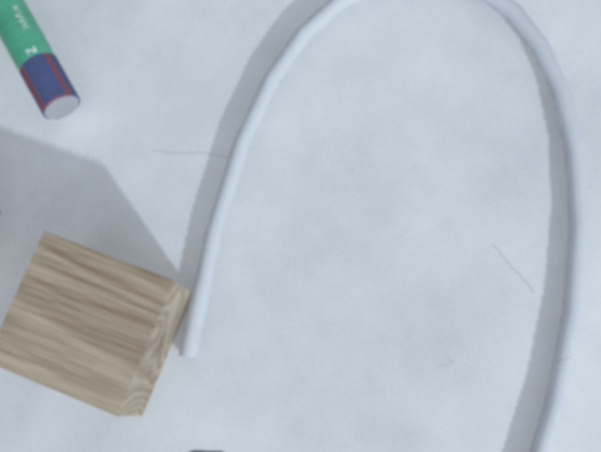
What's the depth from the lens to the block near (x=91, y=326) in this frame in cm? 23.5 centimetres.
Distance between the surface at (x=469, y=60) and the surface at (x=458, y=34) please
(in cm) Somewhere around 1.1 centimetres.
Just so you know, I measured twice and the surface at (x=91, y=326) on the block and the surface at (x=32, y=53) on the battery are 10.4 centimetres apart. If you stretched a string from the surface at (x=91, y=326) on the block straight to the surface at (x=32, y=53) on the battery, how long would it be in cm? I get 10.4 centimetres.
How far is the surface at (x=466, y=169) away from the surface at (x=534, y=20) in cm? Straight line: 6 centimetres.
